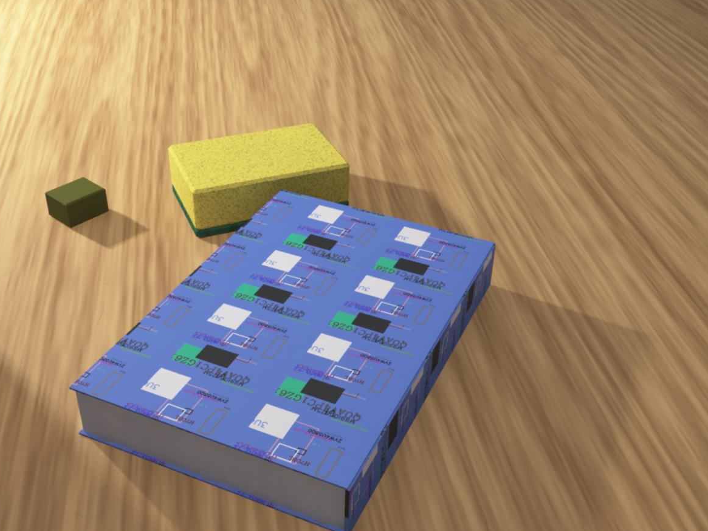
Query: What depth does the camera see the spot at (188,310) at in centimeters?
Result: About 47 cm
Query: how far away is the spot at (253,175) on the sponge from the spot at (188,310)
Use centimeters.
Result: About 14.3 cm
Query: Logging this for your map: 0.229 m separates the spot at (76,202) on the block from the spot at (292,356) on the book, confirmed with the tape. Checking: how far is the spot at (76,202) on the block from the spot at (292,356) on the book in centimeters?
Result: 22.9 cm
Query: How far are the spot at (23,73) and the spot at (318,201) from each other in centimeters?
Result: About 39.3 cm
